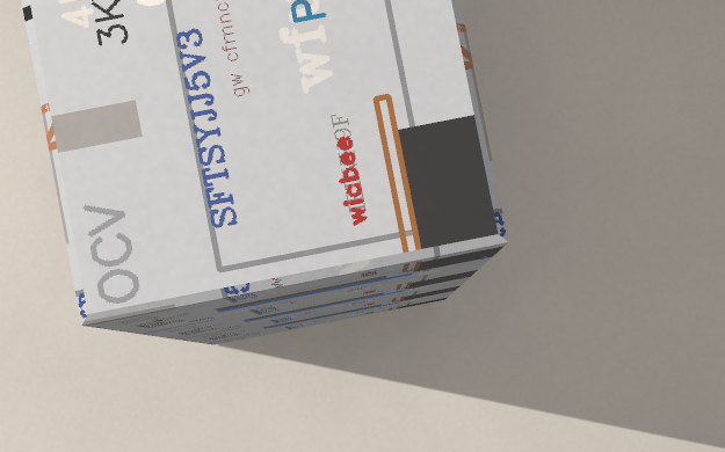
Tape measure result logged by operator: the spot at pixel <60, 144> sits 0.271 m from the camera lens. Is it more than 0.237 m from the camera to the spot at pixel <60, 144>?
Yes
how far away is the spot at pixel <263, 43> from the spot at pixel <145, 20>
The distance from the spot at pixel <145, 20> to the spot at pixel <263, 43> is 0.014 m.
